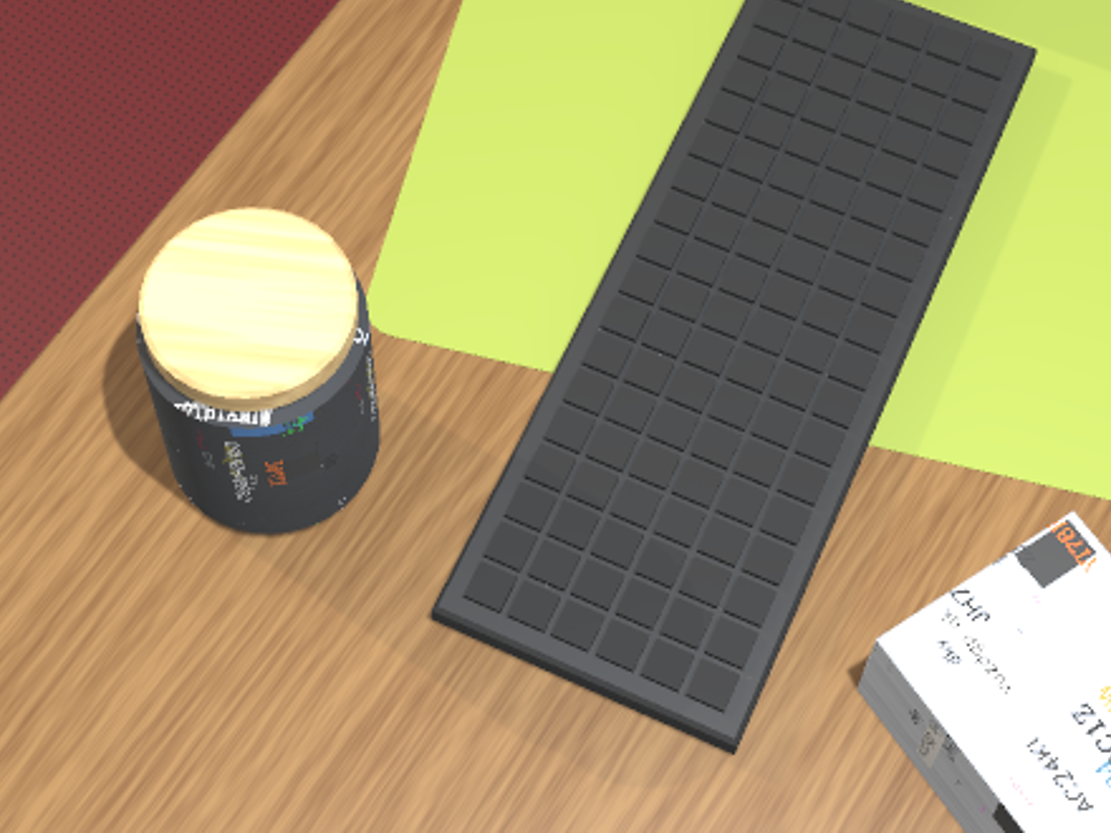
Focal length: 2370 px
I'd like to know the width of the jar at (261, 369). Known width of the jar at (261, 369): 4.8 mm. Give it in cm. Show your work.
4.8 mm can't be right, so I'll go by the picture.
Distance ≈ 88.8 cm
Opposite edges: (155, 400), (368, 339)
Size in the image = √((368 − 155)² + (400 − 339)²) = 222 px
Physical size = distance × size in the image / focal length = 88.8 × 222 / 2370 = 8.3 cm
